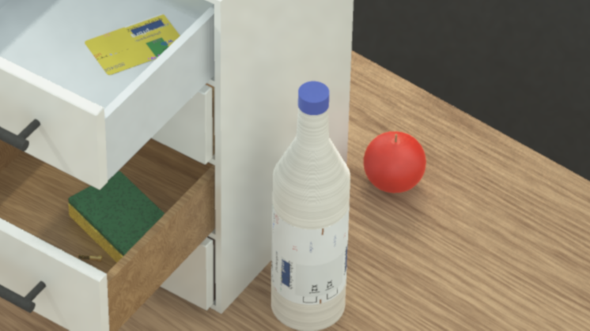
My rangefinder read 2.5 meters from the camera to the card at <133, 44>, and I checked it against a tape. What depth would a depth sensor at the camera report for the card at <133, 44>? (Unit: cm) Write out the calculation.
Distance from the camera ≈ 250.0 cm (your figure)
There's nothing to calculate: the depth is 250.0 cm.
